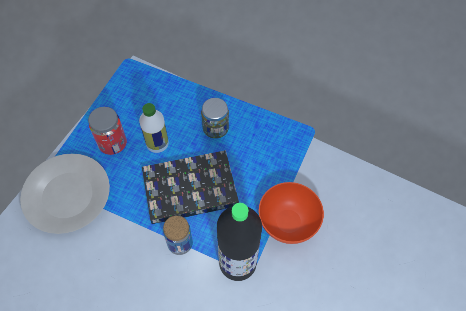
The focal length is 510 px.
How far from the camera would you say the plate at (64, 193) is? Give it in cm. It's 126 cm away.
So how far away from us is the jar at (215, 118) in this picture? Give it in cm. Its depth is about 126 cm.
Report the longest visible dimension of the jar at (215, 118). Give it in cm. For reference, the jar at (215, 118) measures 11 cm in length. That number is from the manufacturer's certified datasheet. That's given as 11 cm.
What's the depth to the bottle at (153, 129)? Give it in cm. It's 125 cm away.
